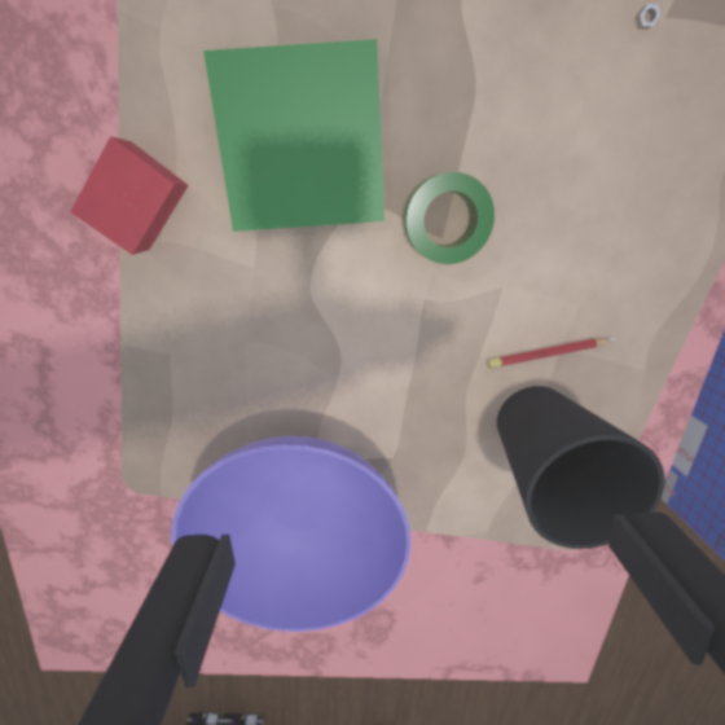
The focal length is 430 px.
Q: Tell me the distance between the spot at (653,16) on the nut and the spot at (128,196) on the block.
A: 0.303 m
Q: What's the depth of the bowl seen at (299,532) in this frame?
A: 0.354 m
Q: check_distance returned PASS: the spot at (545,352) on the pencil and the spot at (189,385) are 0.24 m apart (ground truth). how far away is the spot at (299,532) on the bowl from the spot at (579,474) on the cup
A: 0.207 m
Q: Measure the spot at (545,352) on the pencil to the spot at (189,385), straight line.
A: 0.24 m
